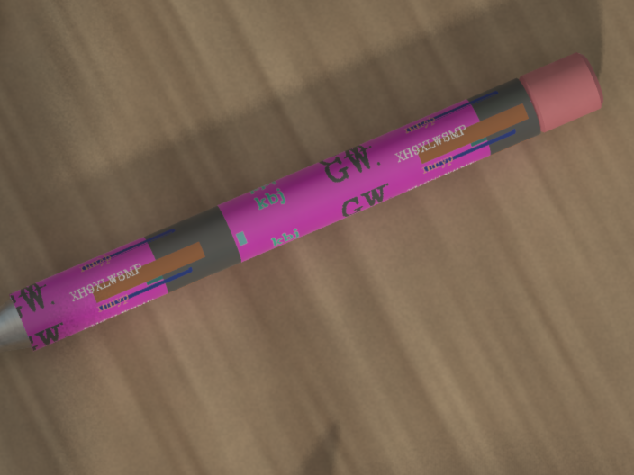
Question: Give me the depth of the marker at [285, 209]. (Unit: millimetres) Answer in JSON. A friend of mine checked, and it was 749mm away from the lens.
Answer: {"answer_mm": 749}

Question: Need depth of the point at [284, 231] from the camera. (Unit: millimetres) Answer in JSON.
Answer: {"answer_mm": 750}

